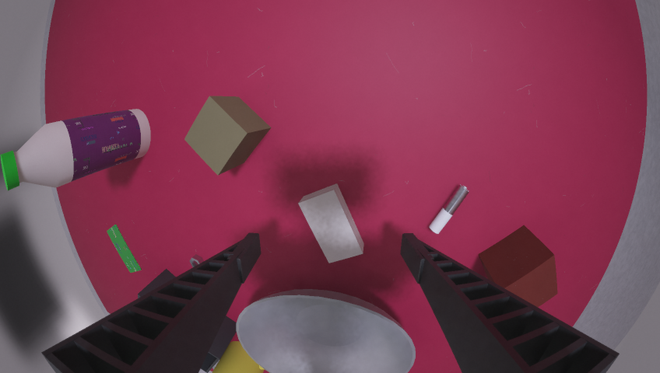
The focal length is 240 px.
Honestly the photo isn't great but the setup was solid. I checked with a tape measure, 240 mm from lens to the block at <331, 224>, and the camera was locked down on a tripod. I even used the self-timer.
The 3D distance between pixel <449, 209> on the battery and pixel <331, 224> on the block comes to 119 mm.
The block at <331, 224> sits 240 mm from the camera.
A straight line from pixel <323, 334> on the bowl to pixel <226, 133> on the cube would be 305 mm long.
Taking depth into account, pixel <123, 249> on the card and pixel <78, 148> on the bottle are 318 mm apart.
